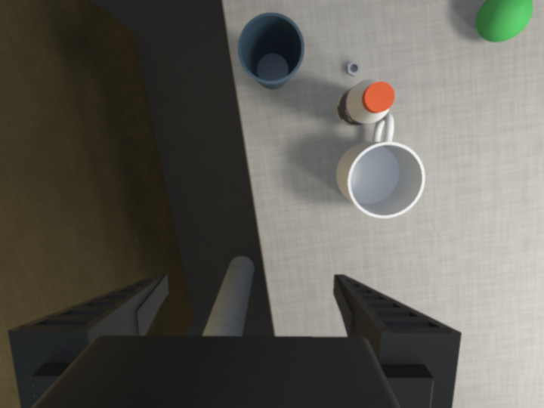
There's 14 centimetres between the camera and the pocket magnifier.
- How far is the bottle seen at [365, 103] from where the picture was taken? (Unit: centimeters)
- Close to 33cm.
